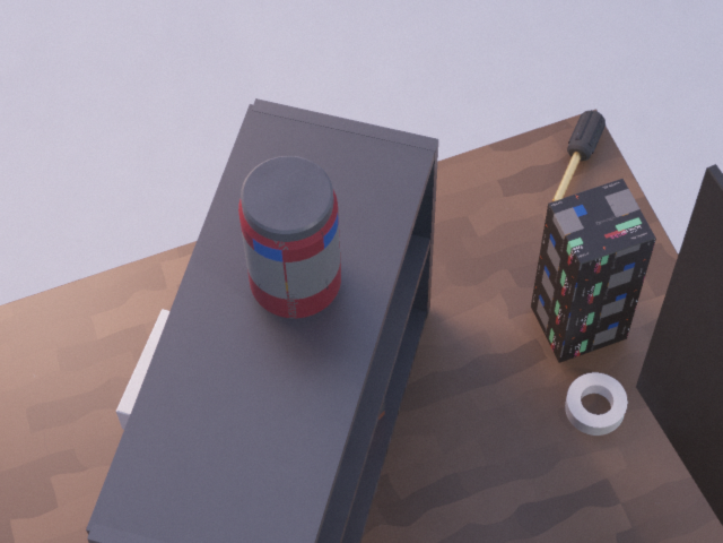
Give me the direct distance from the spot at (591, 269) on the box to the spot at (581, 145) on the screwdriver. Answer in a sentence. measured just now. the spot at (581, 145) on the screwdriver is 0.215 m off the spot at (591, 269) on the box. The spot at (591, 269) on the box and the spot at (581, 145) on the screwdriver are 0.215 m apart.
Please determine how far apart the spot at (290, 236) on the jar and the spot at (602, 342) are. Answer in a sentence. The segment joining the spot at (290, 236) on the jar and the spot at (602, 342) has a length of 0.391 m.
